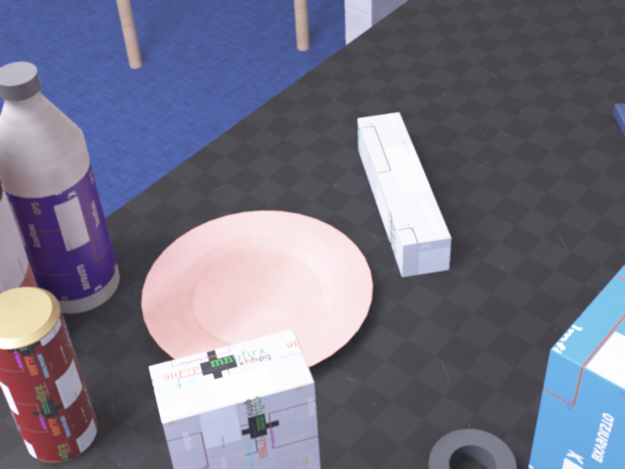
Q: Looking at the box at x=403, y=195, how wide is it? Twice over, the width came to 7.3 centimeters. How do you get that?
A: Real span = 7.3 cm (your figure)
There's nothing to calculate: the width is 7.3 cm.
